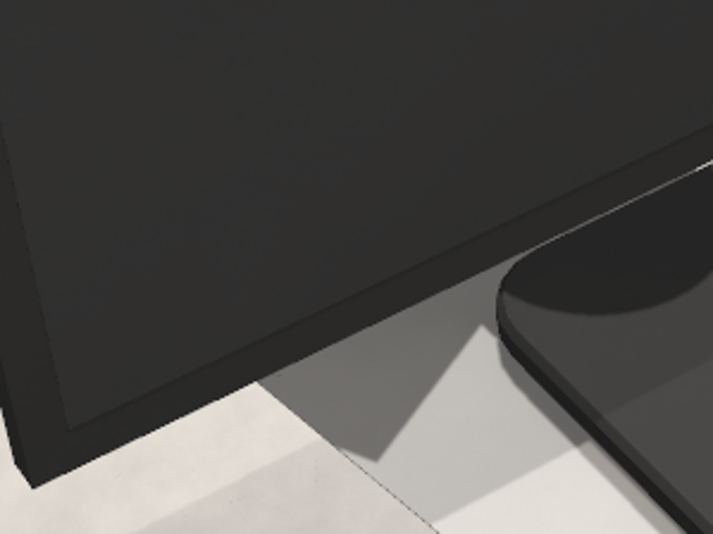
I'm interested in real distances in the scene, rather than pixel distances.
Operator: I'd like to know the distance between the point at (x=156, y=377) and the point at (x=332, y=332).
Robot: 3.9 centimeters.
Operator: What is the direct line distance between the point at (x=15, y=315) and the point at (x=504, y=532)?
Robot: 18.6 centimeters.
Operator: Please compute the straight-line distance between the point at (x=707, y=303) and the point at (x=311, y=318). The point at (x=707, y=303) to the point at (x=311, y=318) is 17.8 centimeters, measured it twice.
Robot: 17.8 centimeters.
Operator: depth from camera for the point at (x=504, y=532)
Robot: 54.5 centimeters.
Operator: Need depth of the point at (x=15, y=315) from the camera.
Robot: 39.4 centimeters.
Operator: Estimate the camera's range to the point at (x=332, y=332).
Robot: 44.2 centimeters.
